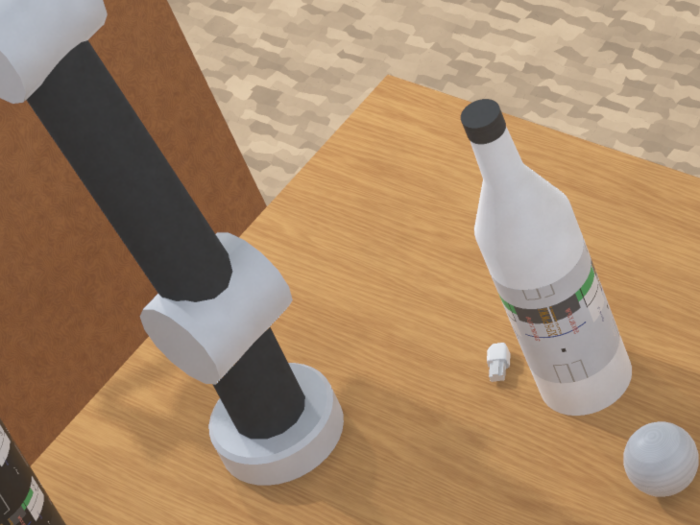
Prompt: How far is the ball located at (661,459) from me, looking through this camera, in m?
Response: 2.17 m

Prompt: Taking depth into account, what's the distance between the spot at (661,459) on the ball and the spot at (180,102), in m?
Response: 0.9 m

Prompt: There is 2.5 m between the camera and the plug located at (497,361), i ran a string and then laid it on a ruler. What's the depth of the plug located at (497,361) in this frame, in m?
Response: 2.5 m

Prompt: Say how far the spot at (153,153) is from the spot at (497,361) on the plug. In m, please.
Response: 0.38 m

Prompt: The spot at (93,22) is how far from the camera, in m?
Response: 2.25 m

